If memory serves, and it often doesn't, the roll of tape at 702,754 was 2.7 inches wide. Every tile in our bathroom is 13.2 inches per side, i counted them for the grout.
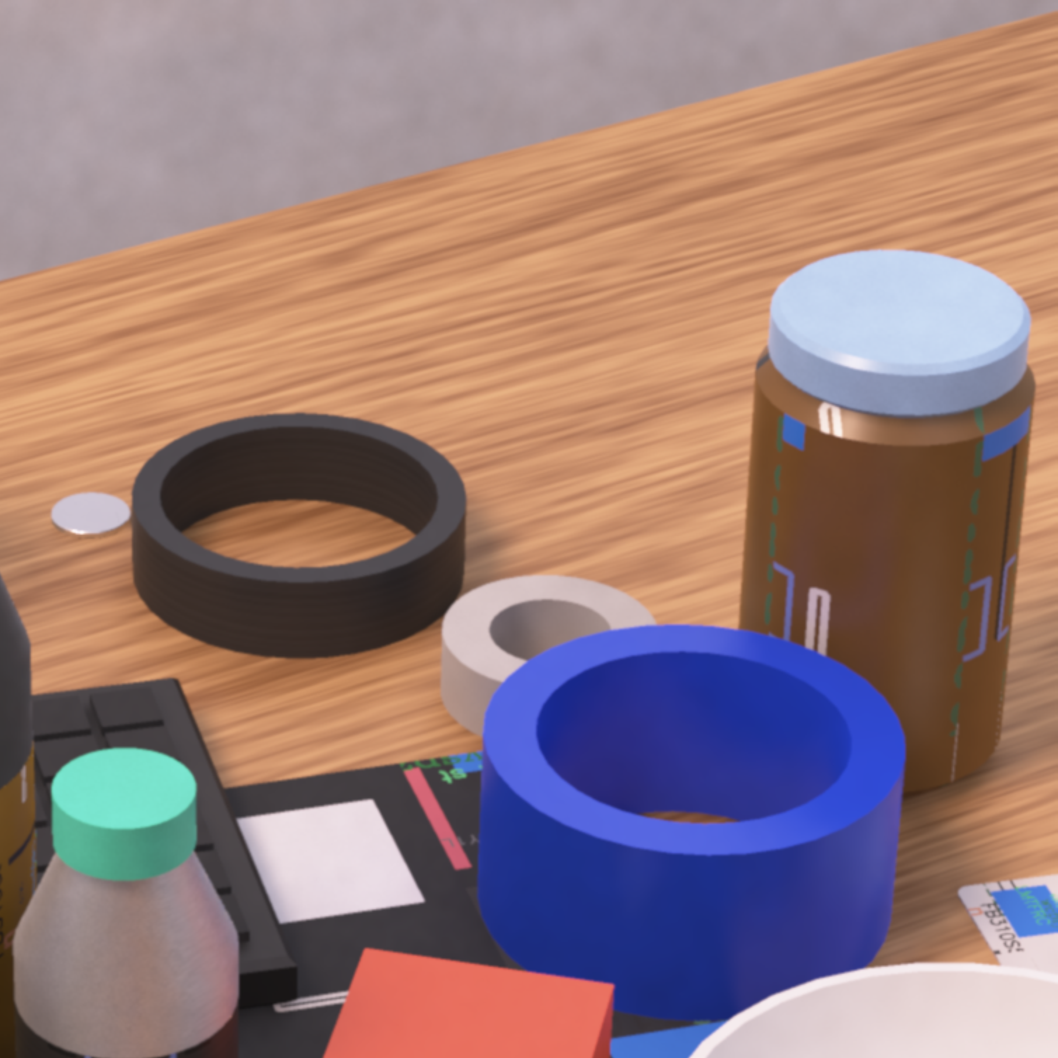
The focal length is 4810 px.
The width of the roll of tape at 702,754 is 3.9 inches.
